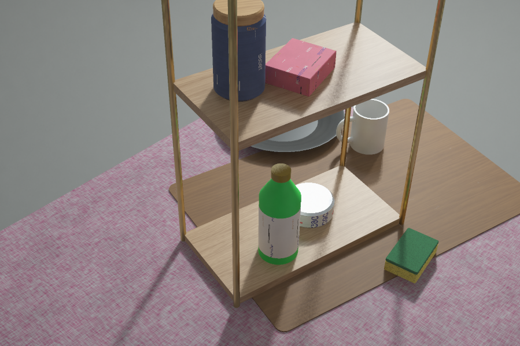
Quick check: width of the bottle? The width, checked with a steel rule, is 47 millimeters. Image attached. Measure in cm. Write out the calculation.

Actual size = 4.7 cm, as given
So the width is 4.7 cm.
